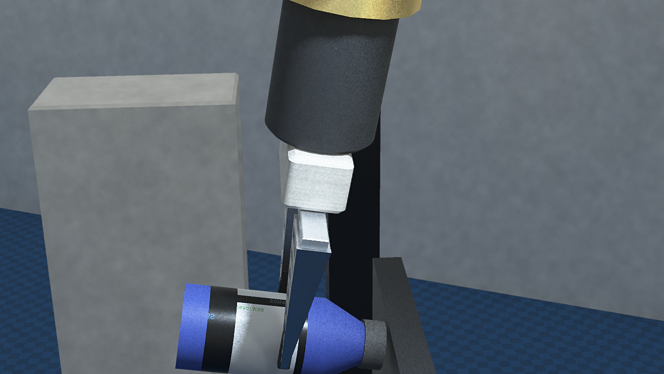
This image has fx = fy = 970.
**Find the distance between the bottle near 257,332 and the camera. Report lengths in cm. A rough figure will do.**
56 cm

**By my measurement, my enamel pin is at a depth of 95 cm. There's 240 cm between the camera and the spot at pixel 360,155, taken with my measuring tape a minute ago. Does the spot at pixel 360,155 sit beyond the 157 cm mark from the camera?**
yes

